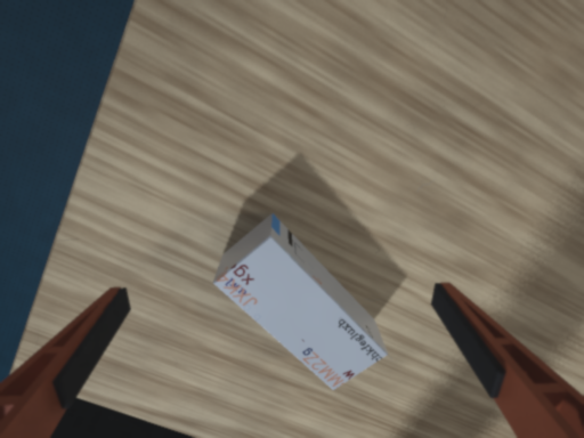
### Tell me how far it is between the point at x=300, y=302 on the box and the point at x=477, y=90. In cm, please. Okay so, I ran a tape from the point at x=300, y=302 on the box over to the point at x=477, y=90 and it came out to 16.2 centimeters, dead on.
16.2

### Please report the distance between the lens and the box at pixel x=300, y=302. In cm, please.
21

